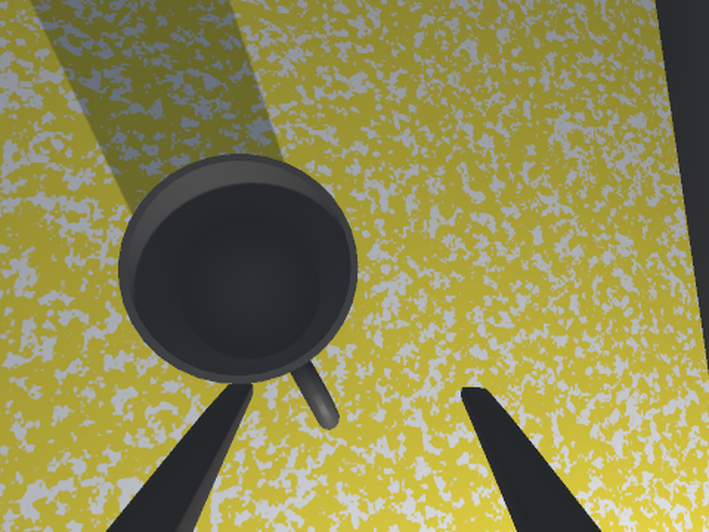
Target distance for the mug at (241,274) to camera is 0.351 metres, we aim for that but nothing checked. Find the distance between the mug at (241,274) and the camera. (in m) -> 0.253
